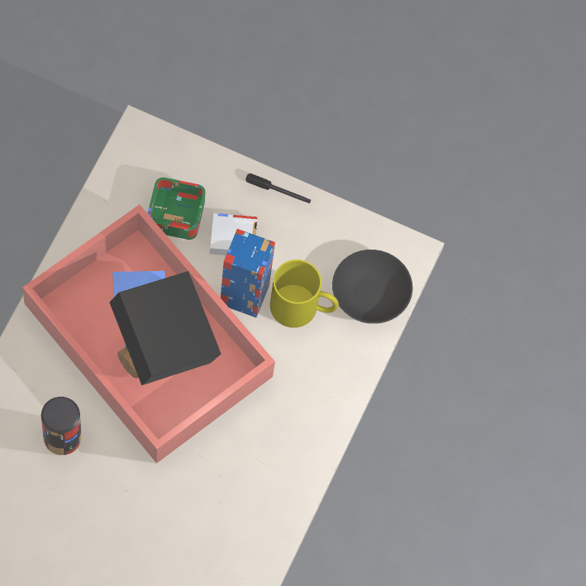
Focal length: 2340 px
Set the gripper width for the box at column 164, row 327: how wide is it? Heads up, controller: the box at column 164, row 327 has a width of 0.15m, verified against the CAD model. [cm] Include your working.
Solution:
True span ≈ 15.0 cm (given)
So the width is 15.0 cm.
